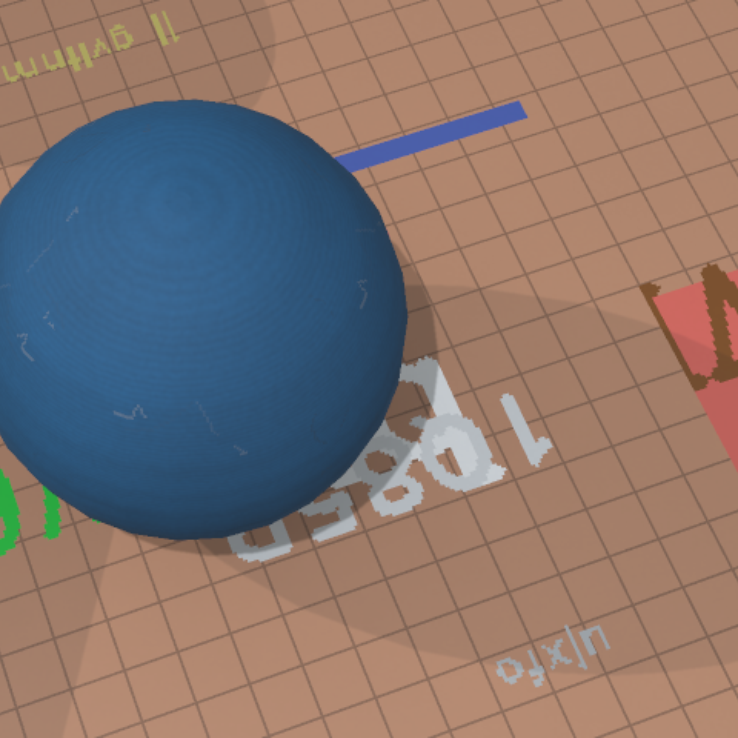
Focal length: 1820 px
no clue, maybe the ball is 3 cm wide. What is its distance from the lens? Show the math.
Real span ≈ 5.8 cm
Edge pixels: (24, 173), (350, 467)
Span in pixels = √((350 − 24)² + (467 − 173)²) = 439 px
Distance from the camera = focal length × real span ÷ span in pixels = 1820 × 5.8 ÷ 439 = 24.0 cm
